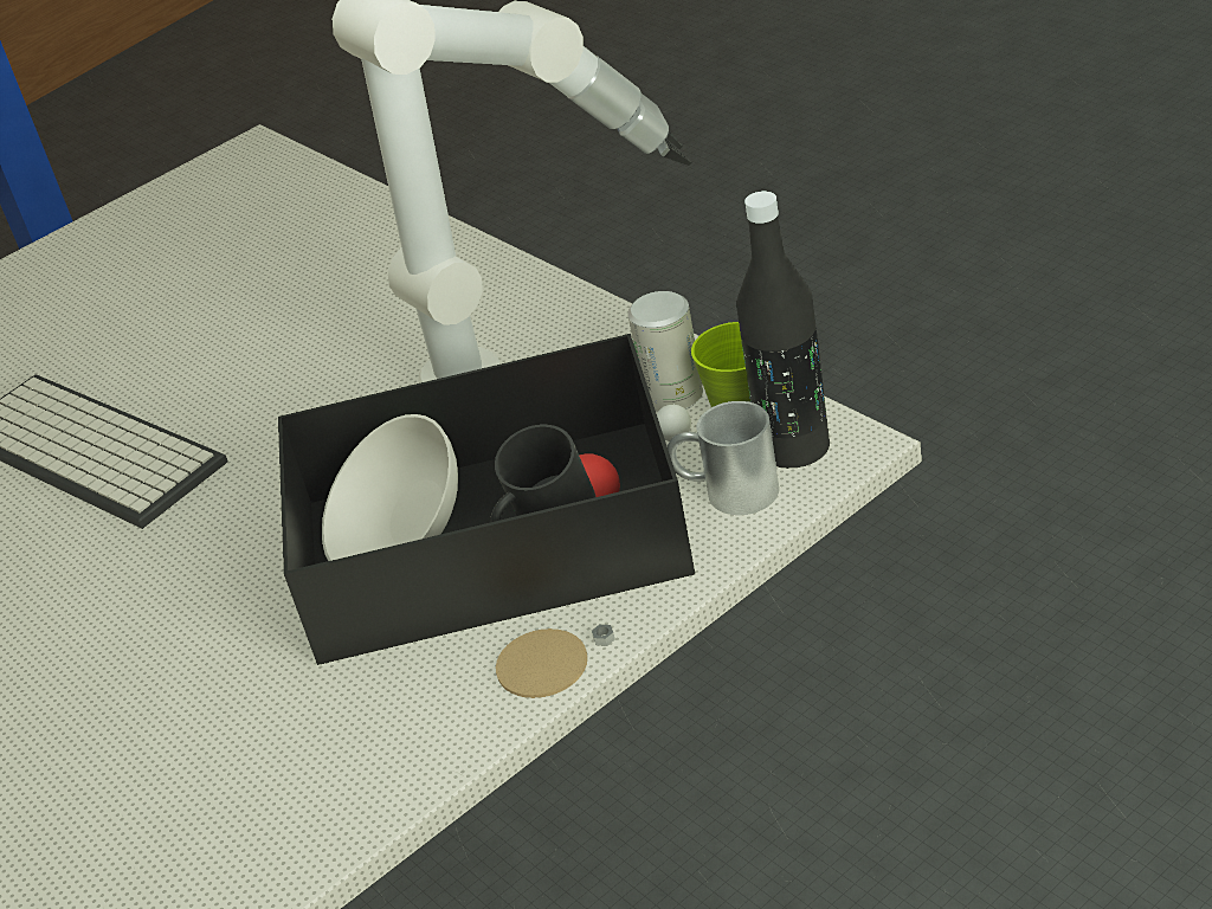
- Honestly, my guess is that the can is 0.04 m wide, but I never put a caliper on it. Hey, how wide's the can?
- Approximately 0.06 m
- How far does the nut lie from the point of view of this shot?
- Approximately 1.75 m
